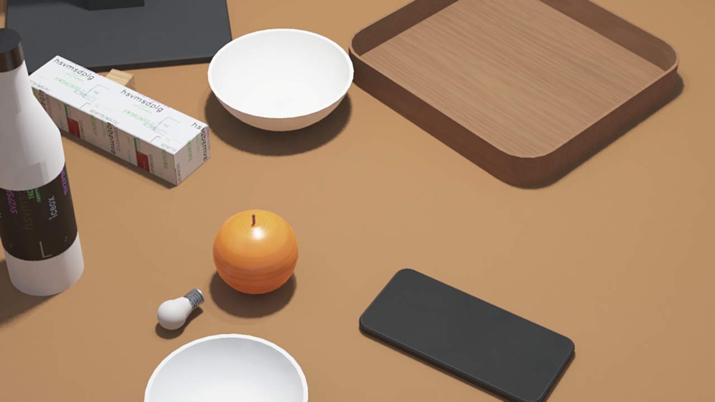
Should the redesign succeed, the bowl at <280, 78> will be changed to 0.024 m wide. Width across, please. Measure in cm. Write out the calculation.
Depth ≈ 124.4 cm
Endpoints: (208, 80), (351, 80)
Span in pixels = 351 − 208 = 143 px
Focal length ≈ 1370 px
Physical span = depth × span in pixels ÷ focal length = 124.4 × 143 ÷ 1370 = 13.0 cm
